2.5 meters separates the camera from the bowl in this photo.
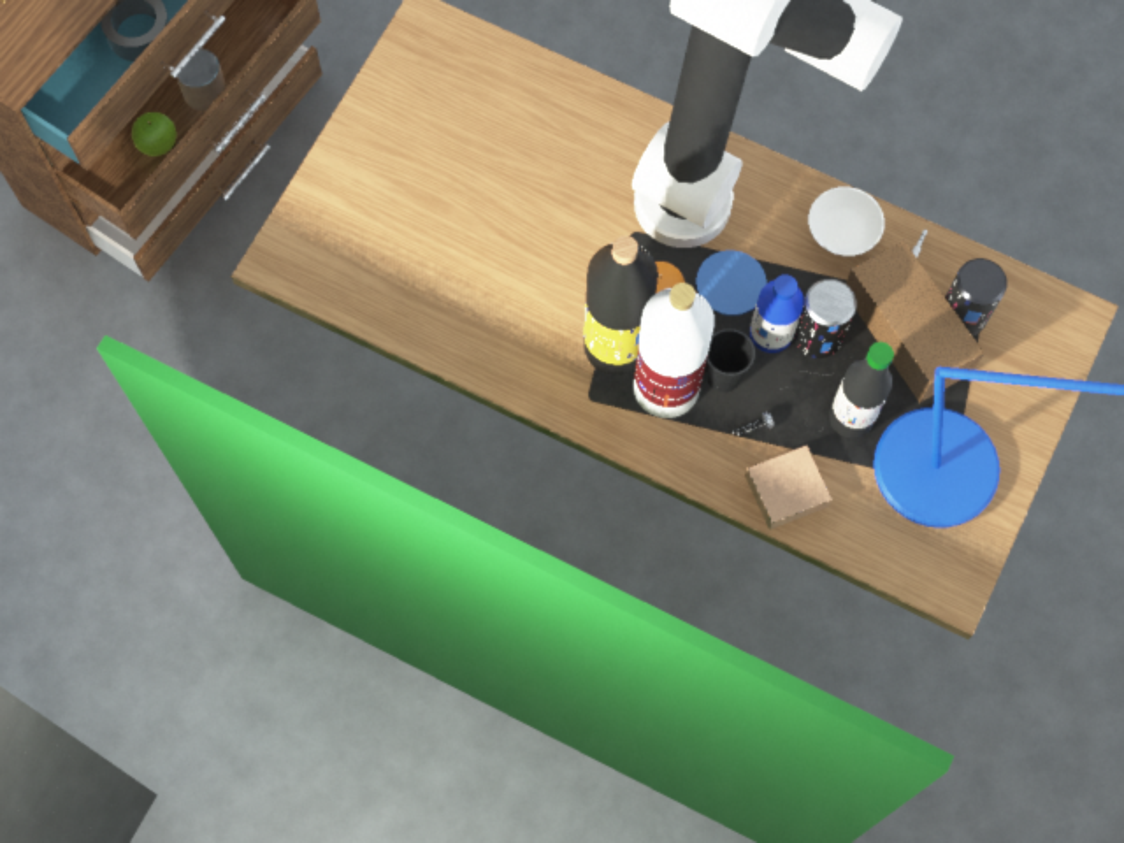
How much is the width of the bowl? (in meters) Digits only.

0.1

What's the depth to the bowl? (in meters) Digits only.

2.5

